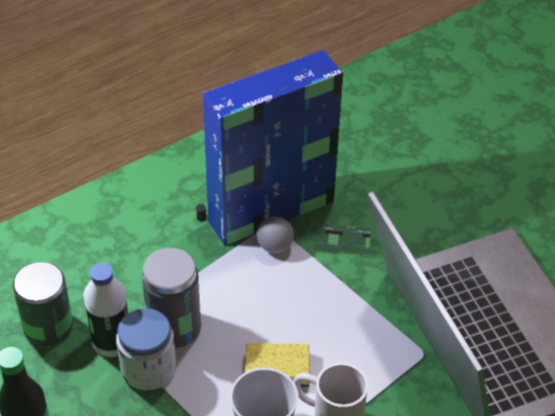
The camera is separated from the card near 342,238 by 196cm.
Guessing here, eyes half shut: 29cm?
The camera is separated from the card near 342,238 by 196cm.
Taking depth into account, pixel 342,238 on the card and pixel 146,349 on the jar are 41cm apart.
